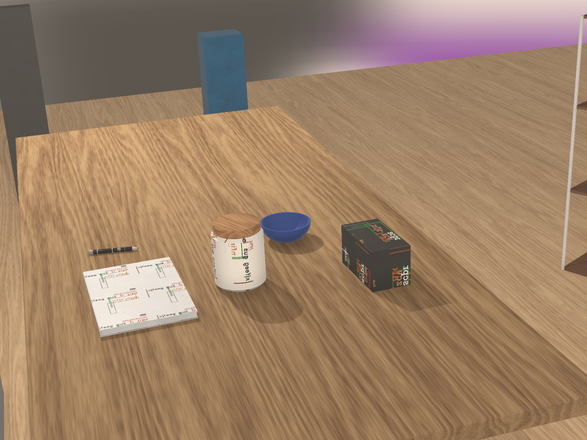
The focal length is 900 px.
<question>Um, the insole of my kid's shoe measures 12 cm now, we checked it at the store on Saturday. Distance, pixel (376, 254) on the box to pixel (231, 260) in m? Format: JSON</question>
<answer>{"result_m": 0.24}</answer>
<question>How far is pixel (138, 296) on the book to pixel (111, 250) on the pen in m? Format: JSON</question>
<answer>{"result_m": 0.22}</answer>
